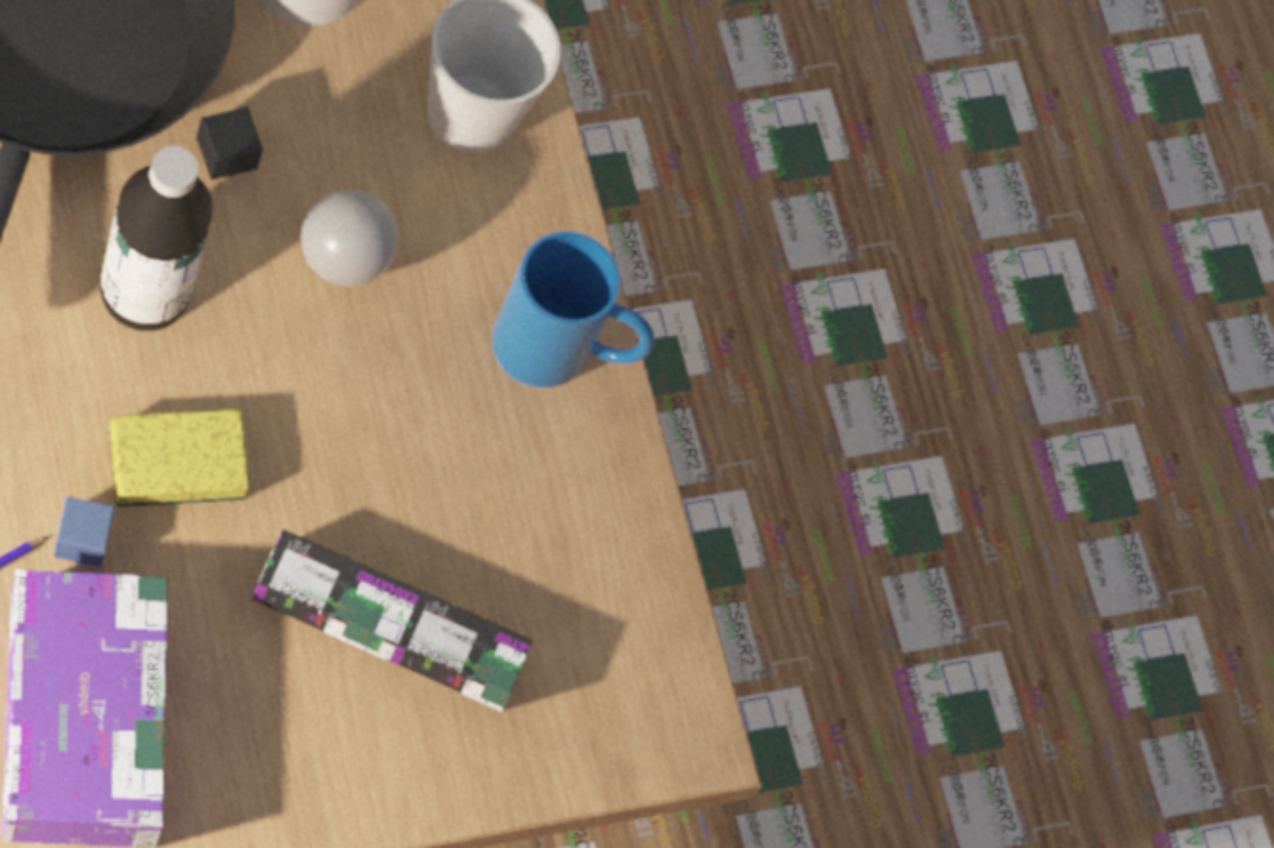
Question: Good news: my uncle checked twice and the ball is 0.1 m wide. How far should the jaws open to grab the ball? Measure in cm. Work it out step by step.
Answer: True size = 10.0 cm (given)
So the width is 10.0 cm.
